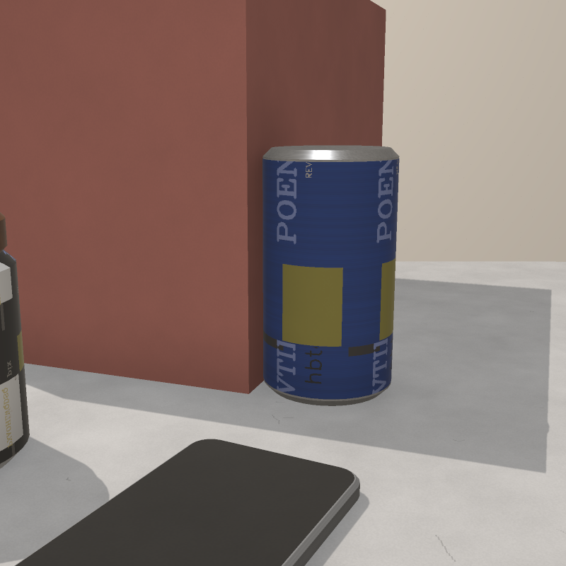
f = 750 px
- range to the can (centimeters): 34.3
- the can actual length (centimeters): 12.2
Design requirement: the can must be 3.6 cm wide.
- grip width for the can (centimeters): 6.3
